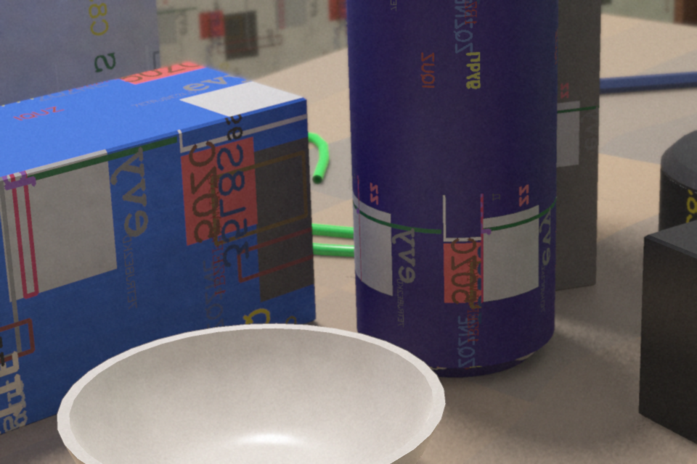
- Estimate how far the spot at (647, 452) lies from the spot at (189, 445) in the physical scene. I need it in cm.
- Roughly 12.3 centimeters.
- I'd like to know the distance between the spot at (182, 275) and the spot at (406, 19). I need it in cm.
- Roughly 10.5 centimeters.
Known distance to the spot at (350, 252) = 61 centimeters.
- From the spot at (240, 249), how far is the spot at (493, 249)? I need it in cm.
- Roughly 8.1 centimeters.
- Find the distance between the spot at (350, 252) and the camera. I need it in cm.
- 61 centimeters.
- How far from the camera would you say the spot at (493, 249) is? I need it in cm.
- Roughly 49.9 centimeters.
